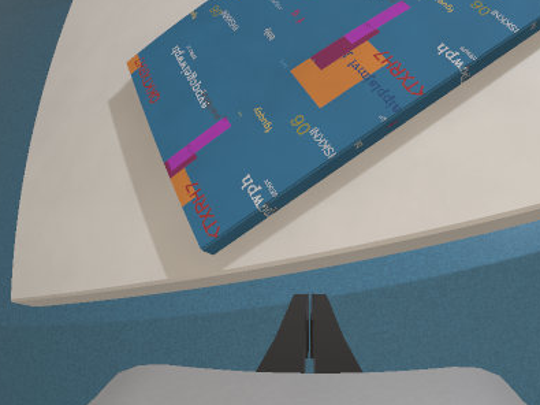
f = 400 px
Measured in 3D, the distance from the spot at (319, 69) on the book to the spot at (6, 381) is 200.9 cm.
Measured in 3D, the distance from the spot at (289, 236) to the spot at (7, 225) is 208.5 cm.
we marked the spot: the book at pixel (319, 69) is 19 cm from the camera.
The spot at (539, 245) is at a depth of 80.6 cm.
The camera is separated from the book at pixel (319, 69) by 19 cm.
